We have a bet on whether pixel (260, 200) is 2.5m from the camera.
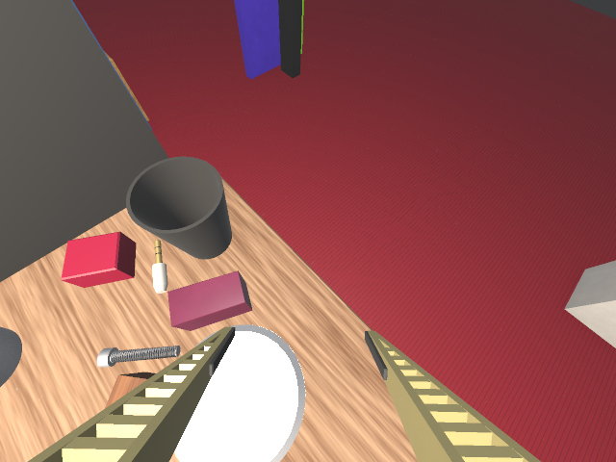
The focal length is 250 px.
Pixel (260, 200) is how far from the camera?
1.361m
